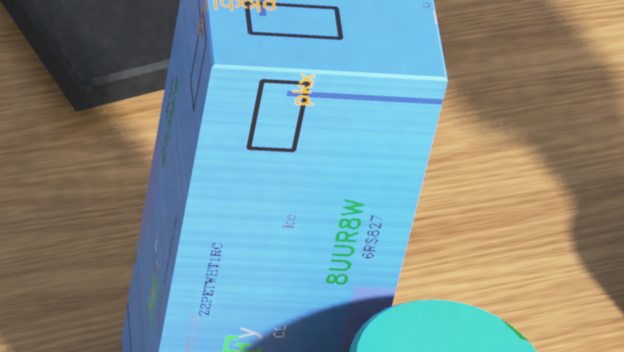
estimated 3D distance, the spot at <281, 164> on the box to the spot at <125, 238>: 19.5 centimeters
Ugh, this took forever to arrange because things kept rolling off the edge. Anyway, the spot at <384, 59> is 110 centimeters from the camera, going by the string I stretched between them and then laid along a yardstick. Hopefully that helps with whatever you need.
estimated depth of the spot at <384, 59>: 110 centimeters
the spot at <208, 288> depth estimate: 115.3 centimeters
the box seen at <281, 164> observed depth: 111.7 centimeters
